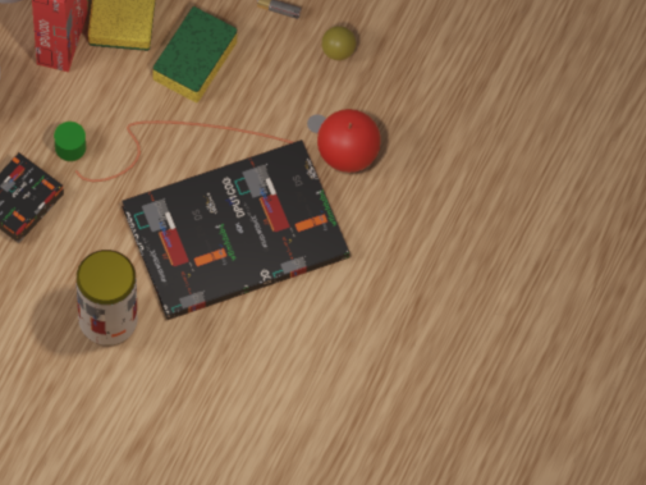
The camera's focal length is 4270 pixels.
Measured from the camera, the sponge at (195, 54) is 4.85m away.
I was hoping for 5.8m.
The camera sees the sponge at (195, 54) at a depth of 4.85m.
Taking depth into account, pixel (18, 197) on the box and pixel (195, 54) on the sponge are 0.26m apart.
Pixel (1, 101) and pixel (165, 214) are 0.24m apart.
